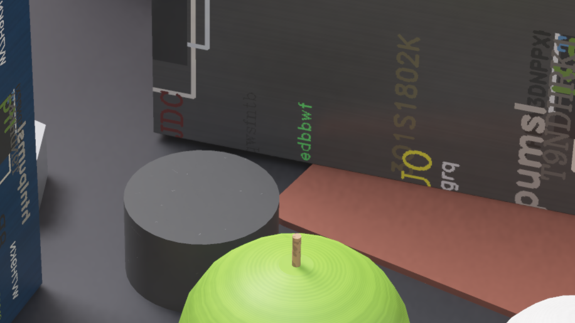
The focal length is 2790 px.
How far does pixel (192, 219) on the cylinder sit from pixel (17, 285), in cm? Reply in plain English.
~5.7 cm
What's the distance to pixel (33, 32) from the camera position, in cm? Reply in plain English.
The camera is 98.5 cm from pixel (33, 32).
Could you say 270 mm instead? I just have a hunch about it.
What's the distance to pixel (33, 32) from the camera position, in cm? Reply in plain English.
Maybe 98.5 cm.
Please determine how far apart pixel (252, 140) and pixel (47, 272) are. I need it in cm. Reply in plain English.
8.9 cm or so.
